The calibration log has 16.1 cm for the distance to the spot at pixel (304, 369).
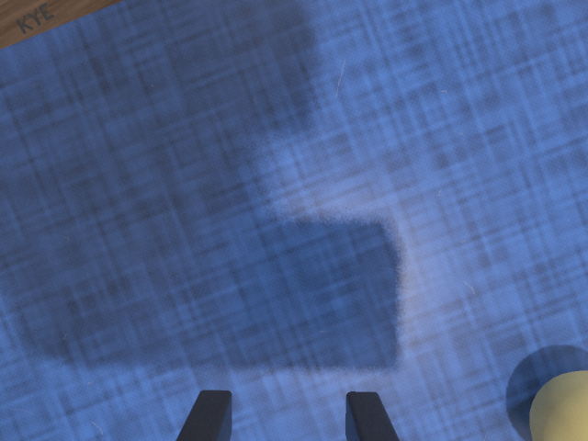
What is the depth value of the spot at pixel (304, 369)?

16.1 cm.

